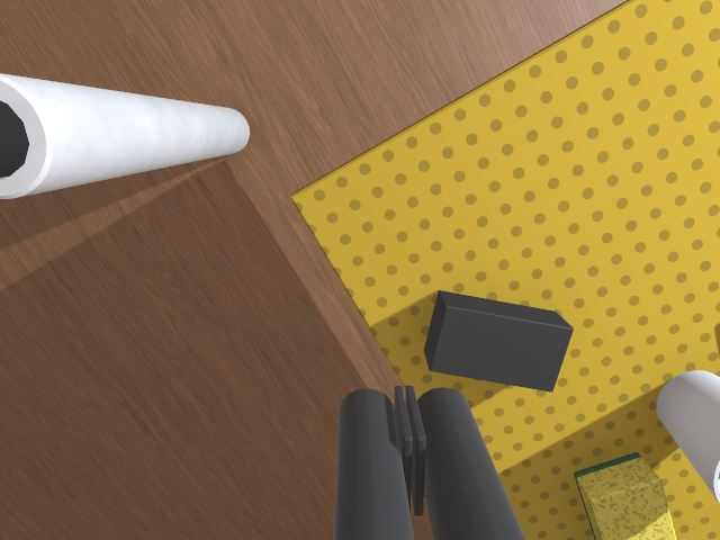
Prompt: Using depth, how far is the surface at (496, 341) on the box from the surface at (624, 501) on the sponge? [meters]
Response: 0.192

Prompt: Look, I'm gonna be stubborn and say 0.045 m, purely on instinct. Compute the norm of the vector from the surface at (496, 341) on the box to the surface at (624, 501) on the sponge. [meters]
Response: 0.192

